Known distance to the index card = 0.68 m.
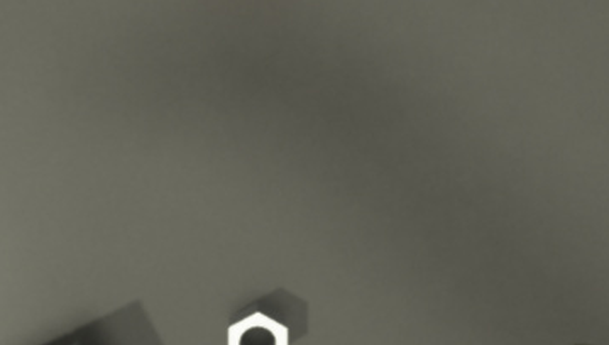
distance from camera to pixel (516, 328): 0.288 m.
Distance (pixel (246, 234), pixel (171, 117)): 0.039 m.
